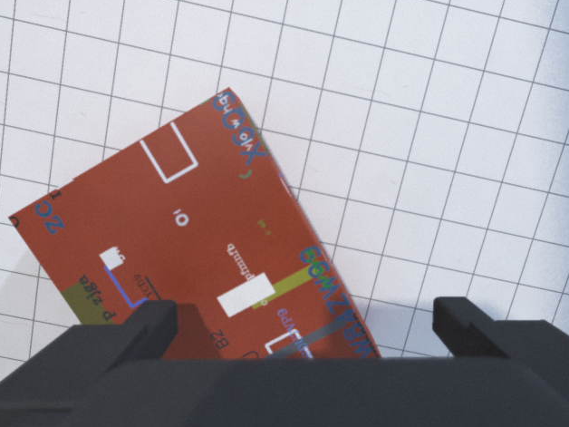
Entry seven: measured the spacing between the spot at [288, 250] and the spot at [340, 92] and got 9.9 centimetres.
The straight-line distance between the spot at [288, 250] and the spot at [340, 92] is 9.9 centimetres.
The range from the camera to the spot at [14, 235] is 24.1 centimetres.
